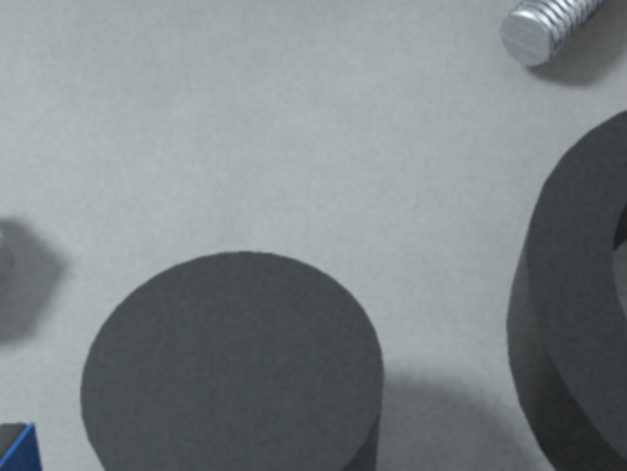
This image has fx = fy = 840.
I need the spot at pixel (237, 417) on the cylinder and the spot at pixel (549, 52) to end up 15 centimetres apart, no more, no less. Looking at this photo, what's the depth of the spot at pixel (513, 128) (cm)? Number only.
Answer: 21
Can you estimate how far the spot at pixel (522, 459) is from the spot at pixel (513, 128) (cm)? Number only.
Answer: 9
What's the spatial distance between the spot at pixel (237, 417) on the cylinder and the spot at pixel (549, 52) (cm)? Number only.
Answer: 13
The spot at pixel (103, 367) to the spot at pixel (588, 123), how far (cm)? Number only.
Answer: 14
